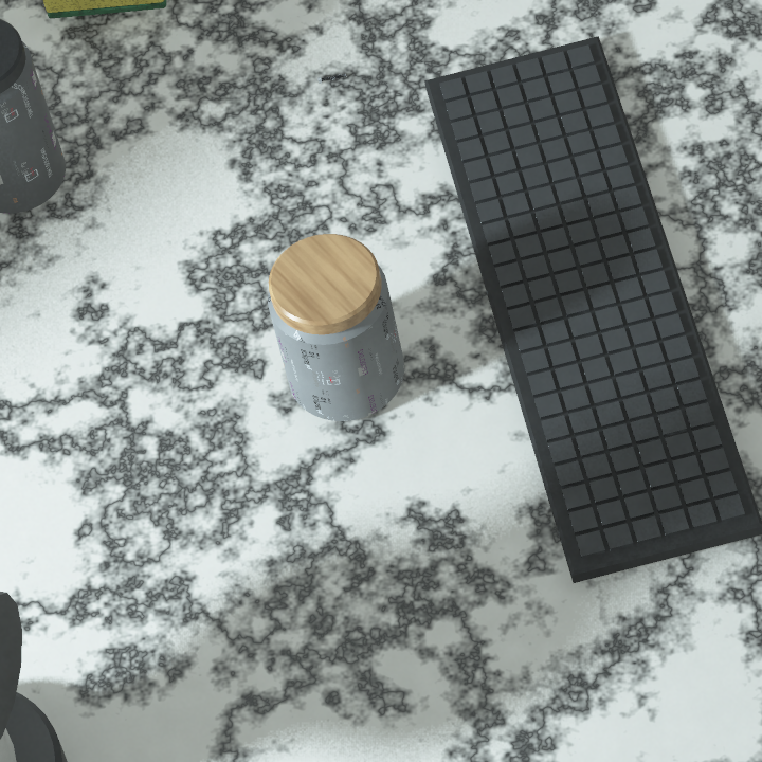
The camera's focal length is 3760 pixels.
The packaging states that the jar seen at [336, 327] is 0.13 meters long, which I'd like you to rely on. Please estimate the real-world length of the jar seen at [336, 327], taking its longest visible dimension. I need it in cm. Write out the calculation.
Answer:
Real span = 13.0 cm (your figure)
Answer: 13.0 cm
